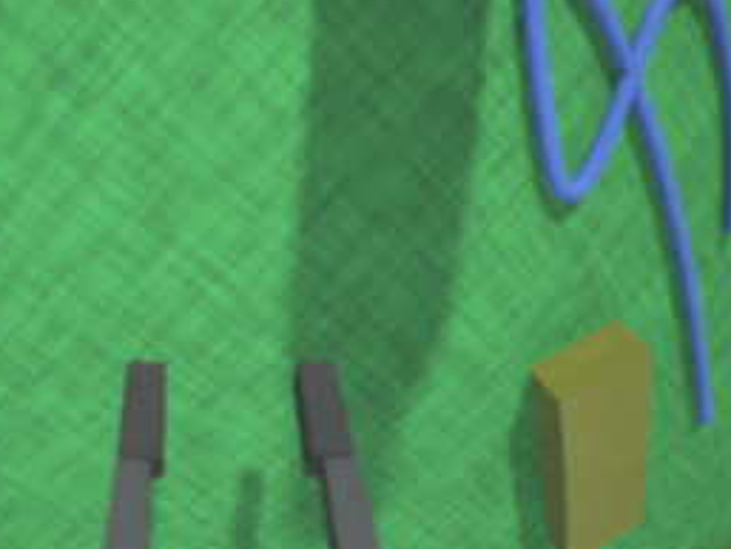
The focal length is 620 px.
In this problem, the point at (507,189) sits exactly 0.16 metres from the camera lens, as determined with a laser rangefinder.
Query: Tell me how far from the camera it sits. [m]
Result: 0.16 m
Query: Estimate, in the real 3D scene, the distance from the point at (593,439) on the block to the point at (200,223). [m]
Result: 0.137 m
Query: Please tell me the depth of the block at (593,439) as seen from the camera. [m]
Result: 0.185 m
